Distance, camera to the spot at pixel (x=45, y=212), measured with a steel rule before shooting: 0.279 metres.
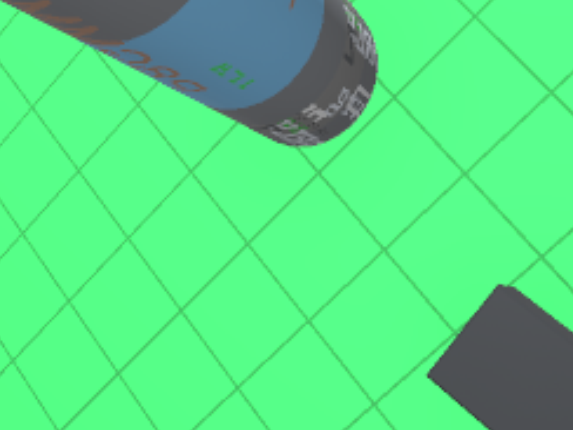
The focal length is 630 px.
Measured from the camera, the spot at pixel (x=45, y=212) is 0.279 metres away.
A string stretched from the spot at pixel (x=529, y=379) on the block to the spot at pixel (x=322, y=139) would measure 0.108 metres.
